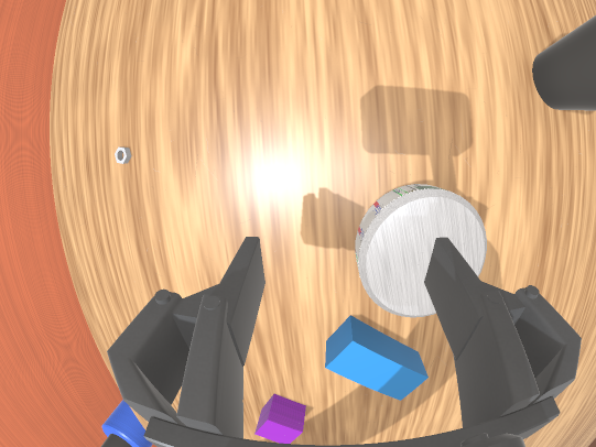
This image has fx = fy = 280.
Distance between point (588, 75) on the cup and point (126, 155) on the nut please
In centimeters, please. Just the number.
33.2
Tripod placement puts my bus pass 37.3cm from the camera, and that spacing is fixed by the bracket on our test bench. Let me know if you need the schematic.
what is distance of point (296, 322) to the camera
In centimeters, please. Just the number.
21
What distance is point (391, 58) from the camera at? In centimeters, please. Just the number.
15.4
